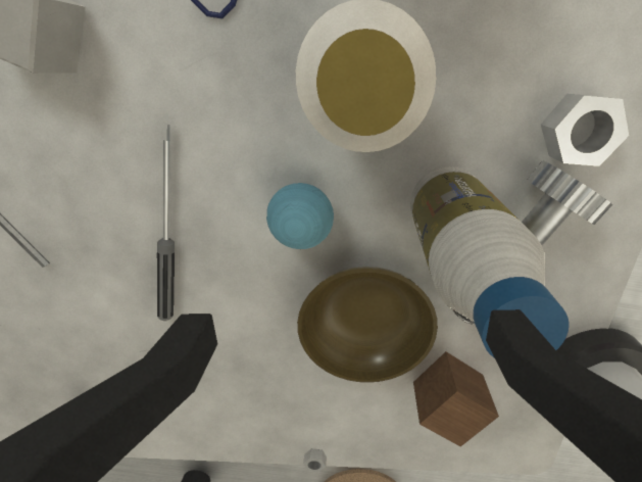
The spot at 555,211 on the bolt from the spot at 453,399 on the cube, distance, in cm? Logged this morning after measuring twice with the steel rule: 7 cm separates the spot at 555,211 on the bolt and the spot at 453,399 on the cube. According to the information above, 7 centimetres.
